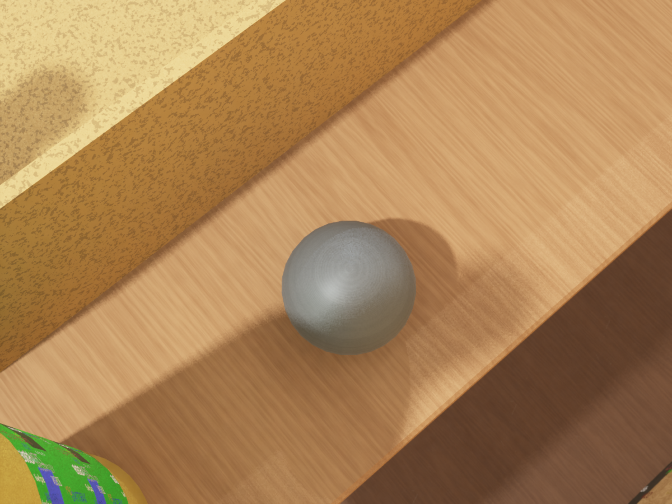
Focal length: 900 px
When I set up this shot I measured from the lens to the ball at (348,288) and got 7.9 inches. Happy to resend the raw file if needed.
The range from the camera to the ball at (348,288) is 7.9 inches.
